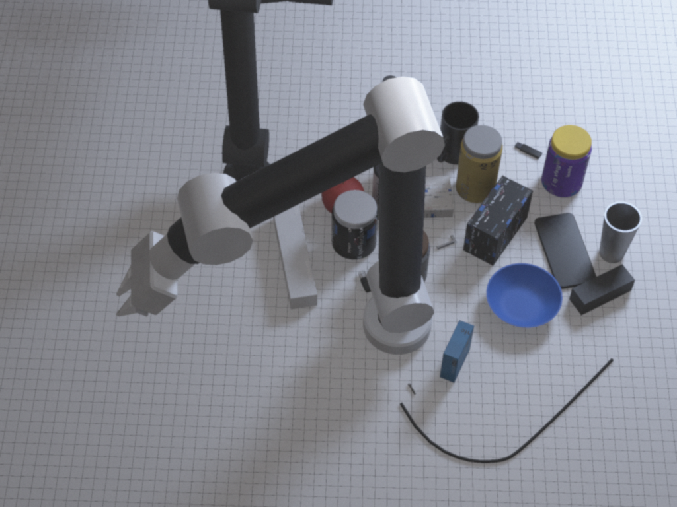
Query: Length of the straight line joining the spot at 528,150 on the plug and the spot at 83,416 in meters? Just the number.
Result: 0.98
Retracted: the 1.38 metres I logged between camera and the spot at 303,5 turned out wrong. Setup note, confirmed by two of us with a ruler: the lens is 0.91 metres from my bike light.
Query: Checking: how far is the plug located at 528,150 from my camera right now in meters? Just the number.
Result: 2.64
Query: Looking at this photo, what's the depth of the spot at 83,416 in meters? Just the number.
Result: 2.32
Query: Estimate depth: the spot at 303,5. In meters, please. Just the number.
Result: 2.86
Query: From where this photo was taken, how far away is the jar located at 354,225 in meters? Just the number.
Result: 2.41
